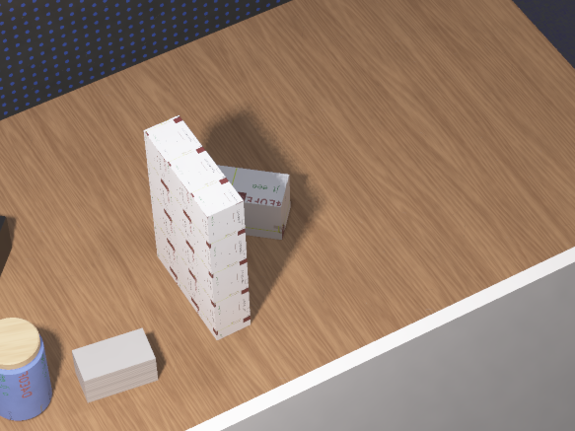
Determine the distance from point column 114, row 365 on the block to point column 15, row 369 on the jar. Around 0.15 metres
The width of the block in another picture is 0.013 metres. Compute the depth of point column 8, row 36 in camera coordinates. Around 3.42 metres
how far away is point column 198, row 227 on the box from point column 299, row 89 Around 0.54 metres
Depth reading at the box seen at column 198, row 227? Around 2.92 metres
